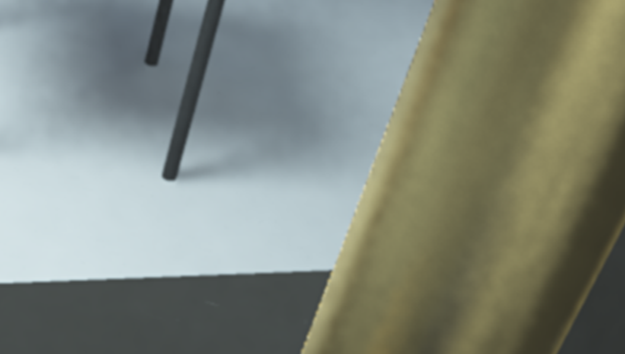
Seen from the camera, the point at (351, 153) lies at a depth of 252 cm.
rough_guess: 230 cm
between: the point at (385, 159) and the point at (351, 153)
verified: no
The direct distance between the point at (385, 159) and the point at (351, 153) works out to 216 cm.
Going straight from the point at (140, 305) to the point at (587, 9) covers 47 cm.
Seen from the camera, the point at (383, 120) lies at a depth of 265 cm.
